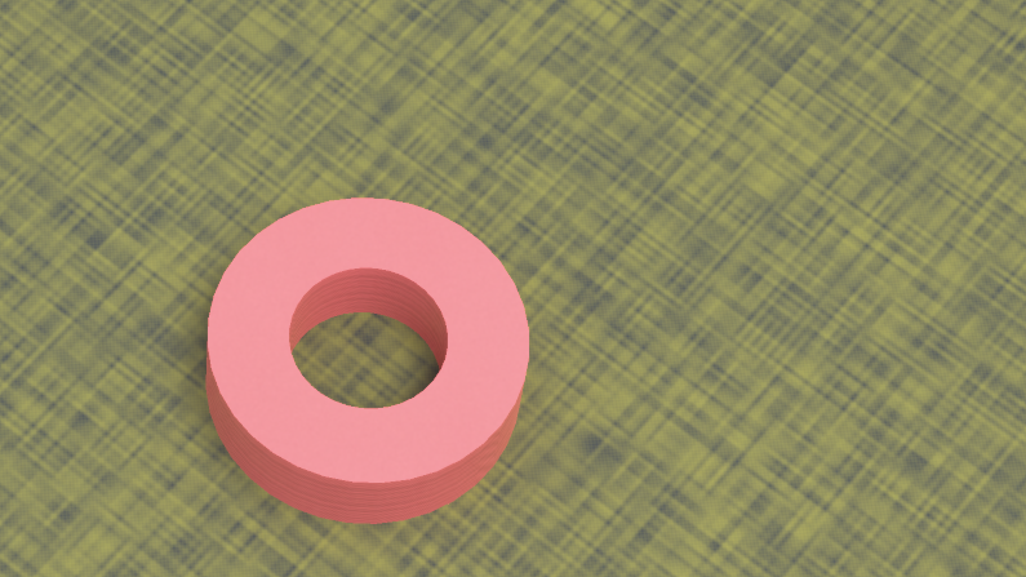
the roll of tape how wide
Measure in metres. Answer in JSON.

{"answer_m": 0.064}

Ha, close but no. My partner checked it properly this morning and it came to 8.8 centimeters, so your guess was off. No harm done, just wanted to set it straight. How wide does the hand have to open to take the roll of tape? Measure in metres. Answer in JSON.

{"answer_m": 0.088}

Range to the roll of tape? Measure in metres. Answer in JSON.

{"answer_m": 1.063}

